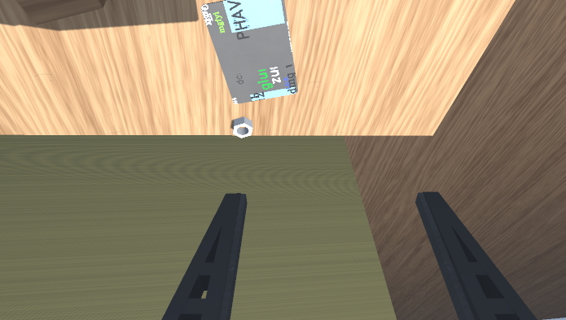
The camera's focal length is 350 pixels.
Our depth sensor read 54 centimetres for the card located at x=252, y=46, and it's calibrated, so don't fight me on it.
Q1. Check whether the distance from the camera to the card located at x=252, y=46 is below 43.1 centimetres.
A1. no

